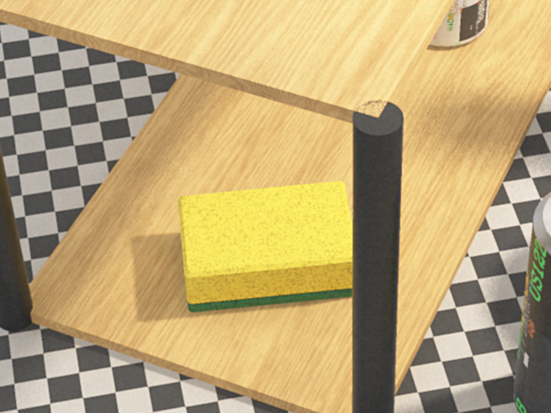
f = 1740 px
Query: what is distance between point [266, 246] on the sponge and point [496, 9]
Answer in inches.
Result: ~10.2 in
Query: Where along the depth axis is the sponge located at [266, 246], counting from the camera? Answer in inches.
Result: ~35.1 in
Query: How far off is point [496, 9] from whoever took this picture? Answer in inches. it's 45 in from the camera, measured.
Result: 45 in
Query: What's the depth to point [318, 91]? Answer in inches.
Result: ~29.9 in
